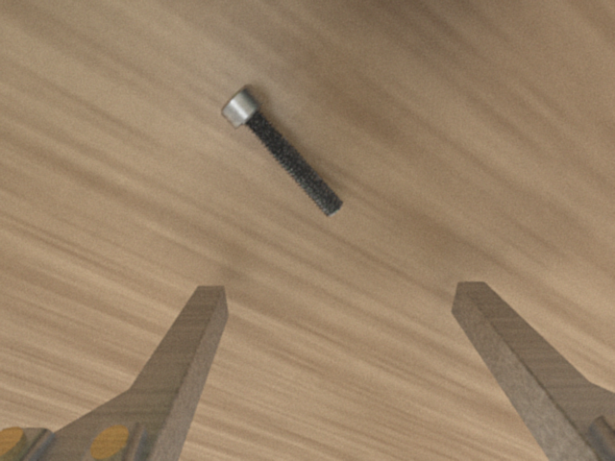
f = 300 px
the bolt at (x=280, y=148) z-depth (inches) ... 2.7
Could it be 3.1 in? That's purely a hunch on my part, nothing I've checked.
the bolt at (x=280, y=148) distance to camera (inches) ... 2.7
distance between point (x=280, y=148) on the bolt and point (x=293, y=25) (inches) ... 1
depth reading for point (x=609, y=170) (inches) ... 3
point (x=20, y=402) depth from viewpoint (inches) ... 5
